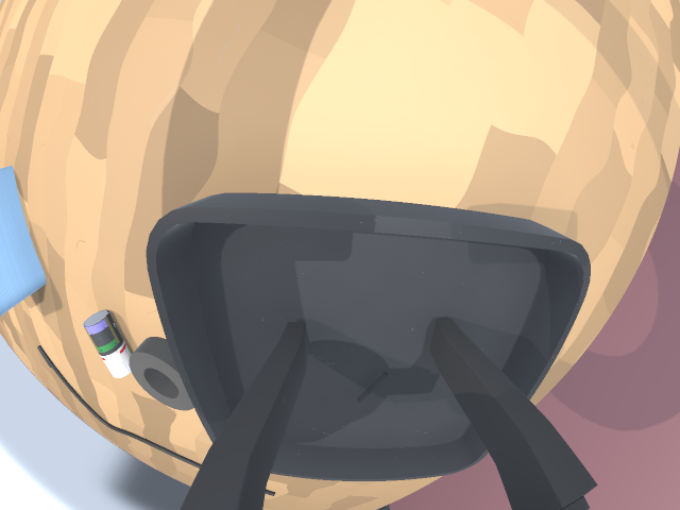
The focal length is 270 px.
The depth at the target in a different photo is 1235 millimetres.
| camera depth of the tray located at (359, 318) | 141 millimetres |
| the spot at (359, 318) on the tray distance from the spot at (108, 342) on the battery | 186 millimetres |
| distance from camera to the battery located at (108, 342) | 141 millimetres |
